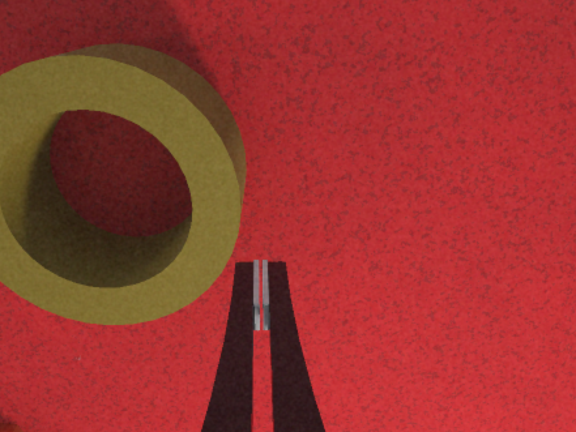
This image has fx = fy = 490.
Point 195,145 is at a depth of 0.18 m.
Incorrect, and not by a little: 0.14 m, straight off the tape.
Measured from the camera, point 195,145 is 0.14 m away.
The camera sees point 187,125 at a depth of 0.14 m.
